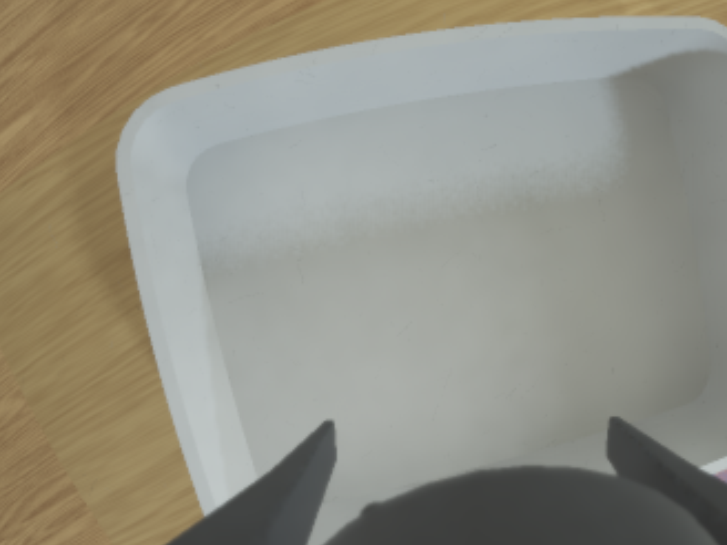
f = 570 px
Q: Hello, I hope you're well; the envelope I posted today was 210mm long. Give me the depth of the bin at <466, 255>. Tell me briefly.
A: Estimated at 299mm.
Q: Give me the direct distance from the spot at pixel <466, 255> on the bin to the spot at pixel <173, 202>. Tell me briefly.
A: Estimated: 153mm.
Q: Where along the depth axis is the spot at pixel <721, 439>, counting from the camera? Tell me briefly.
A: Roughly 240mm.
